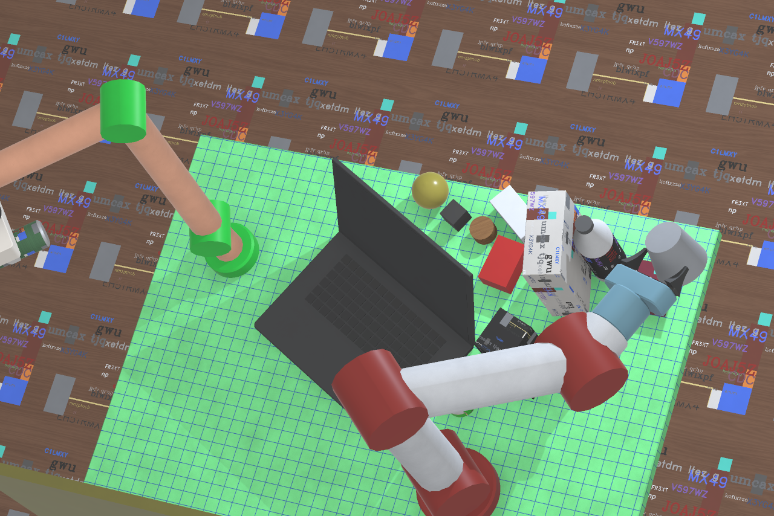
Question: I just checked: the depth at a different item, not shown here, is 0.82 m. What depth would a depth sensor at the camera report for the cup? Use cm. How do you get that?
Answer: Actual size ~ 10.6 cm
Edges: (649, 232), (695, 278)
Apparent size = sqrt((695 - 649)**2 + (278 - 232)**2) = 65 px
Focal length ~ 2910 px
Distance from the camera = focal length * actual size / apparent size = 2910 * 10.6 / 65 = 474.6 cm
